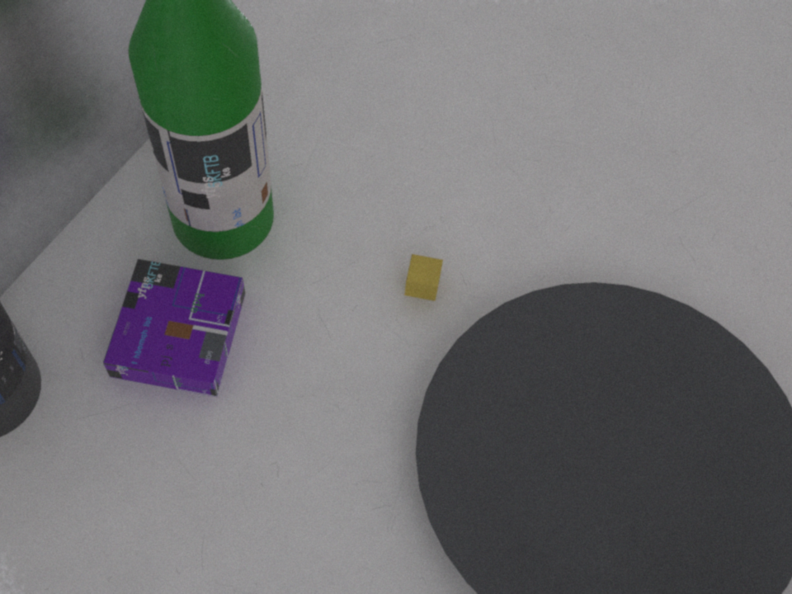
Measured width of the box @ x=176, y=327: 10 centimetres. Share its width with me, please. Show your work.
Real size = 10.0 cm, as given
There's nothing to calculate: the width is 10.0 cm.
